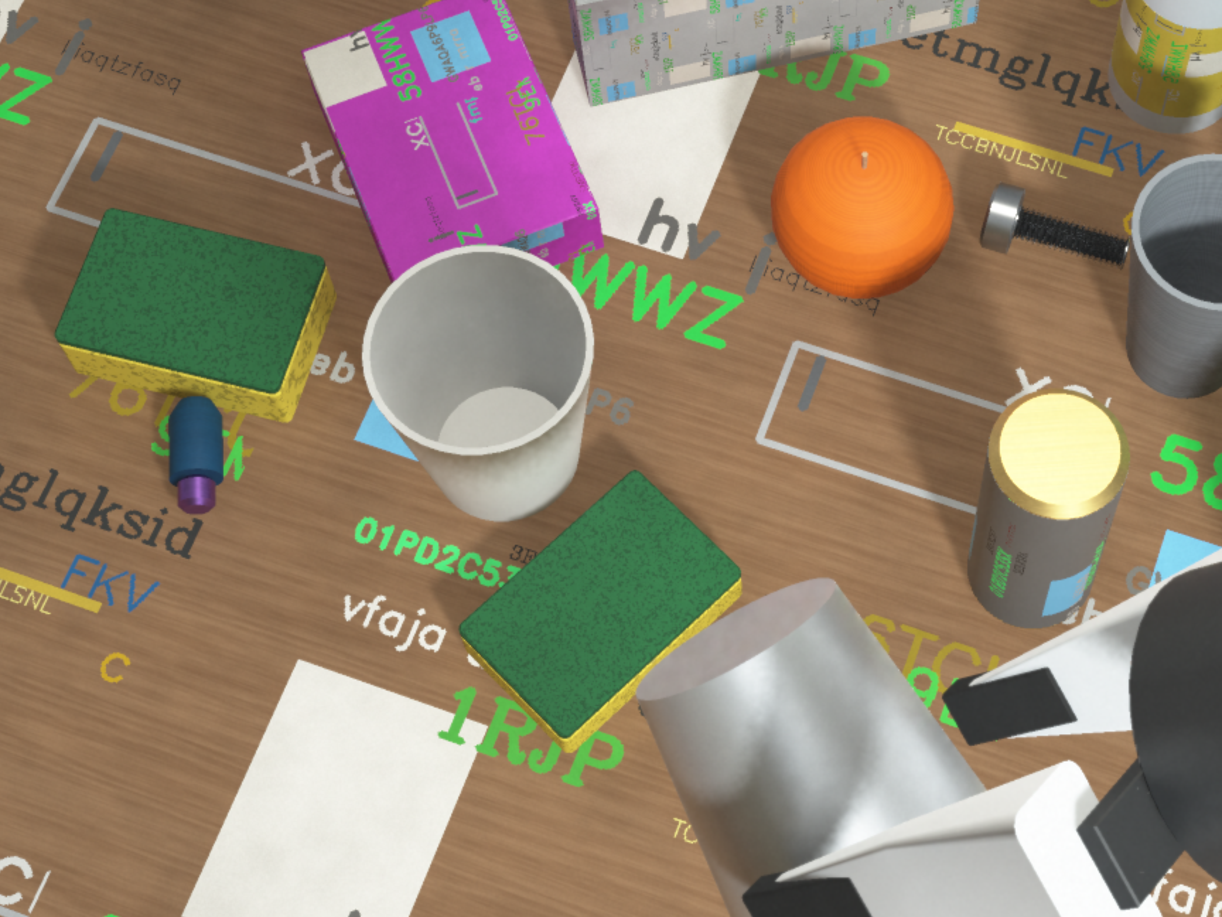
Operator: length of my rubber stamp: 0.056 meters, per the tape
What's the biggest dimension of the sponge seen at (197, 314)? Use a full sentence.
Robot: The longest visible dimension of the sponge seen at (197, 314) is 0.107 meters.
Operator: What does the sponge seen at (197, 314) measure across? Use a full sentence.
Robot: Measured across, the sponge seen at (197, 314) comes to 0.072 meters.
